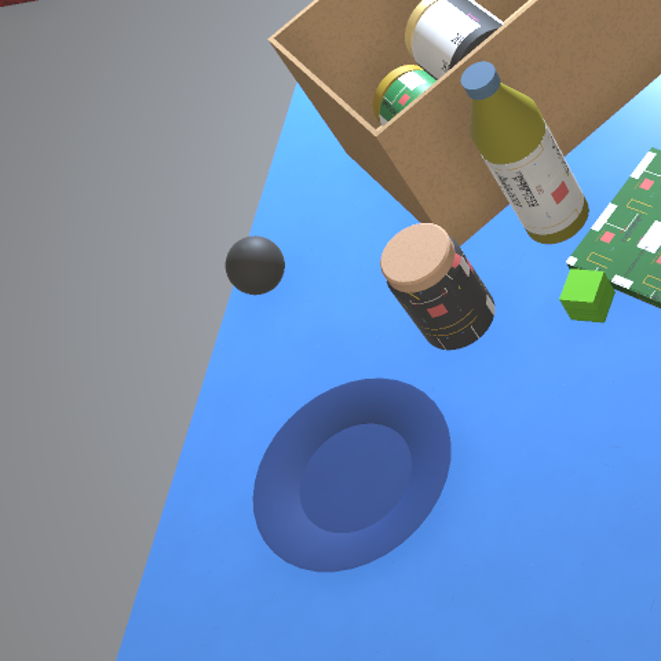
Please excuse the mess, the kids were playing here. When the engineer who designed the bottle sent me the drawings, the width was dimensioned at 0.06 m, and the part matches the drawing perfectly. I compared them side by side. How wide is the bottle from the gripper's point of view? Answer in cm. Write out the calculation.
Actual size = 6.0 cm (from the question)
No estimate is needed, so the answer is 6.0 cm.
